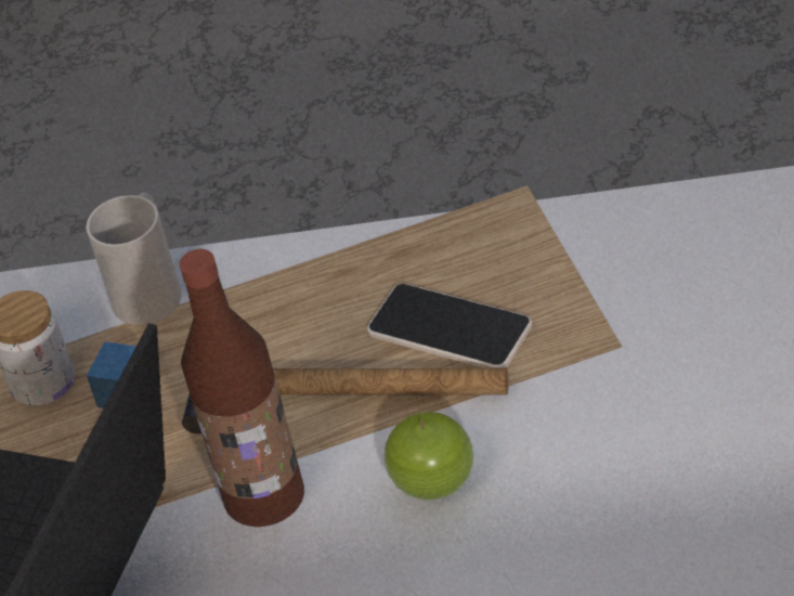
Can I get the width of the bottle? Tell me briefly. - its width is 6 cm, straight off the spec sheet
6 cm
